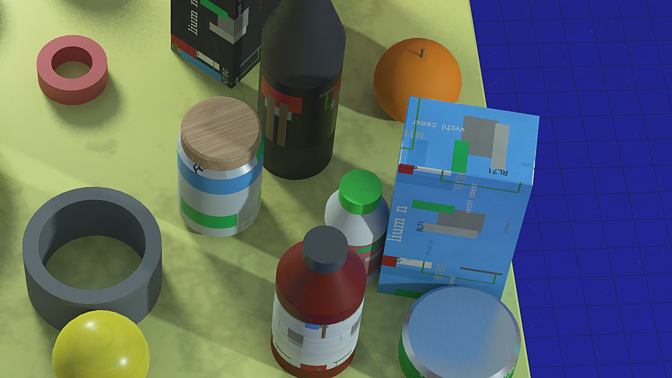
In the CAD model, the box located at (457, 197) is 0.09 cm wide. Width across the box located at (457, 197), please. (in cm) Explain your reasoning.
0.09 cm can't be right, so I'll go by the picture.
Distance from the camera ≈ 126.2 cm
Edges: (392, 194), (524, 214)
Apparent size = sqrt((524 - 392)^2 + (214 - 194)^2) = 134 px
Focal length ≈ 1860 px
True size = distance from the camera * apparent size / focal length = 126.2 * 134 / 1860 = 9.1 cm
